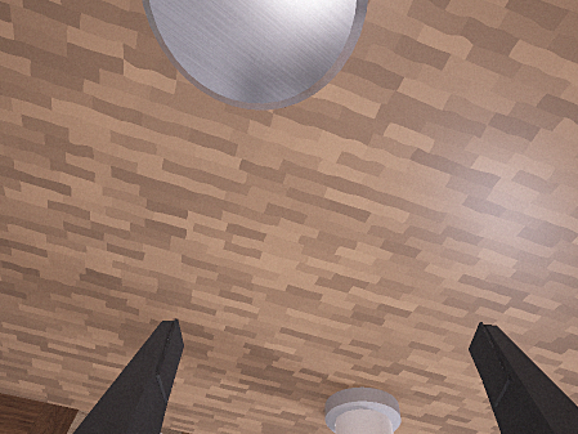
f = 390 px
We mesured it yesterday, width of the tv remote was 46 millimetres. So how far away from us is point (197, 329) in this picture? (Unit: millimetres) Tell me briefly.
About 399 millimetres from the camera.

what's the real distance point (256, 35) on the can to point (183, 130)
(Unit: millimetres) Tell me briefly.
154 millimetres

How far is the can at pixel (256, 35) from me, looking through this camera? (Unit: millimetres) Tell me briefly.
About 129 millimetres from the camera.

